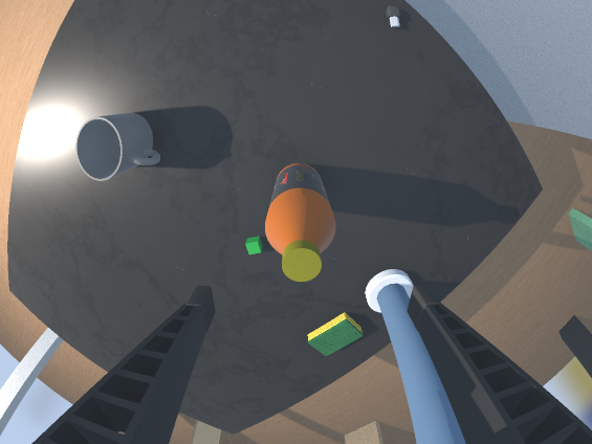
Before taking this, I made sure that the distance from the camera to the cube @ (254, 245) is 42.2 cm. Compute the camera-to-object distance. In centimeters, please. That's 42.2 centimetres.
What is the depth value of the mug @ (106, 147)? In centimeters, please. 35.9 centimetres from the camera.
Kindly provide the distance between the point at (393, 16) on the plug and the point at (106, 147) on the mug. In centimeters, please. 48 centimetres
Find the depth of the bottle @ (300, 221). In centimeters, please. That's 22.9 centimetres.
